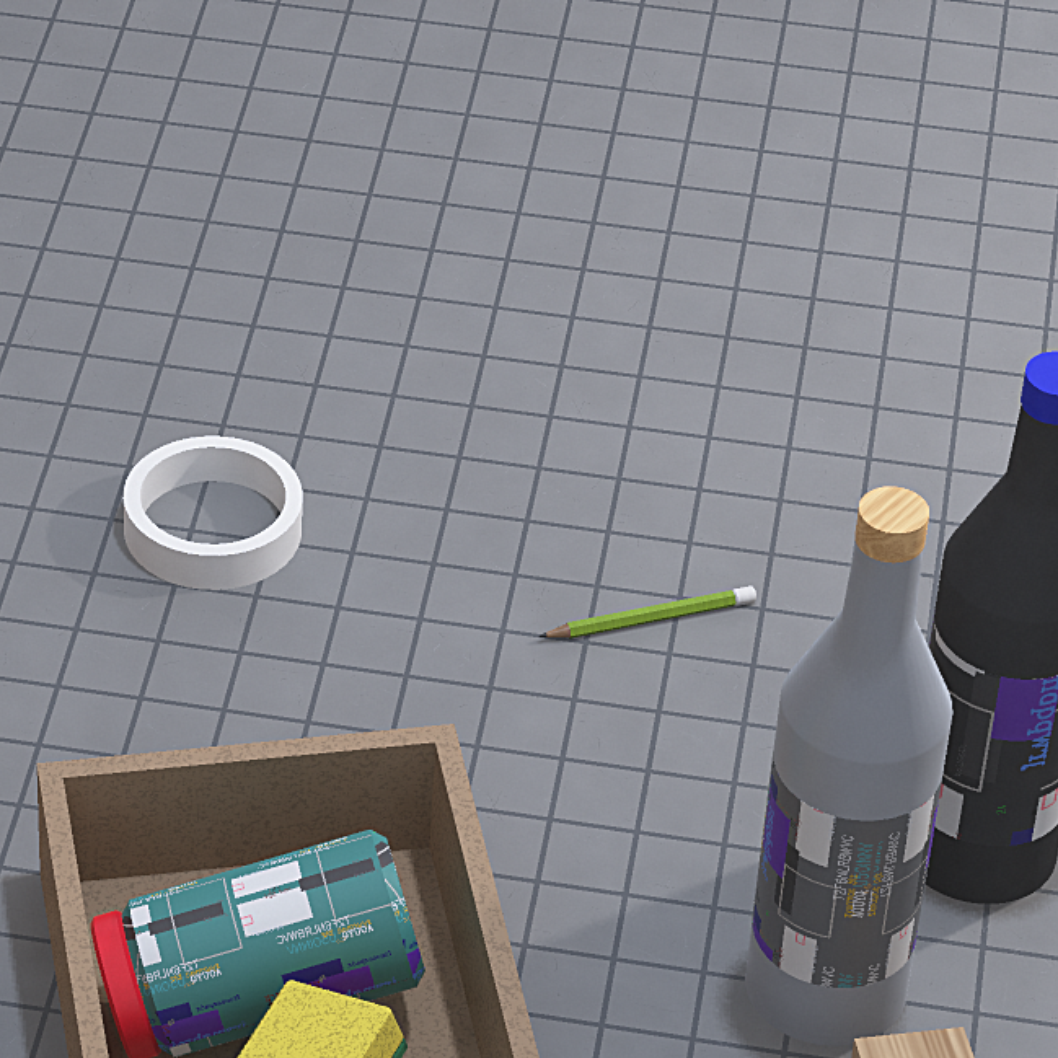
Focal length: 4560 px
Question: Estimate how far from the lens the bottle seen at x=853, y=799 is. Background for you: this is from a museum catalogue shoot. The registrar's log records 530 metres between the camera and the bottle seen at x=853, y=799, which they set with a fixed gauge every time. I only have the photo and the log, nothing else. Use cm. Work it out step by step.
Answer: 530 metres can't be right, so I'll go by the picture.
True span ≈ 7.4 cm
Edges: (773, 752), (940, 778)
Apparent span = √((940 - 773)² + (778 - 752)²) = 169 px
Distance from the camera = focal length × true span / apparent span = 4560 × 7.4 / 169 = 199.7 cm
